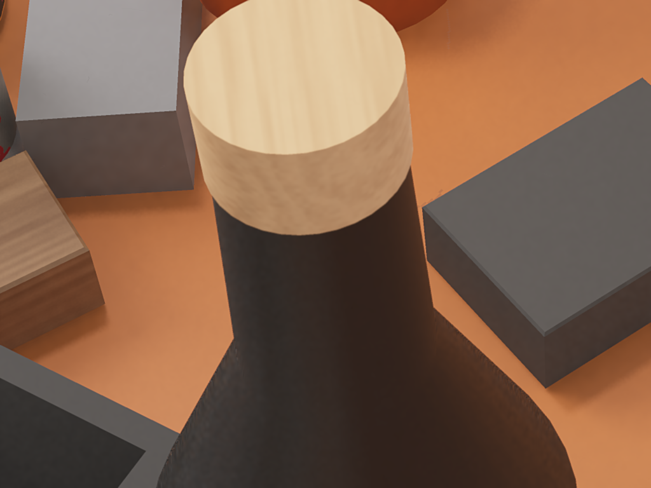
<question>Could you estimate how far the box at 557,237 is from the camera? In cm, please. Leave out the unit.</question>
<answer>61.1</answer>
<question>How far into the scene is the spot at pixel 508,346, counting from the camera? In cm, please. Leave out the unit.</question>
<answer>62.1</answer>
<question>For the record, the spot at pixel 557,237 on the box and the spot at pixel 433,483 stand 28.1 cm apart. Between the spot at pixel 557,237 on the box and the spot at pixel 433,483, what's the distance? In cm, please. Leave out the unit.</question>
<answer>28.1</answer>
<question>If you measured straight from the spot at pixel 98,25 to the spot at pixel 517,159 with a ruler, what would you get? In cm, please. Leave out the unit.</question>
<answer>13.9</answer>
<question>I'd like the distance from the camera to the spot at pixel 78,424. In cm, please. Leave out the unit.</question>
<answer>53.4</answer>
